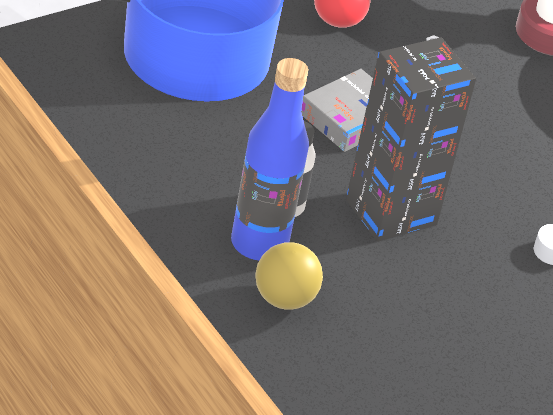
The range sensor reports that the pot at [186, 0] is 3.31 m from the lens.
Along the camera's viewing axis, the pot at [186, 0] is 3.31 m out.
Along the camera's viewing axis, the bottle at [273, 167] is 2.82 m out.
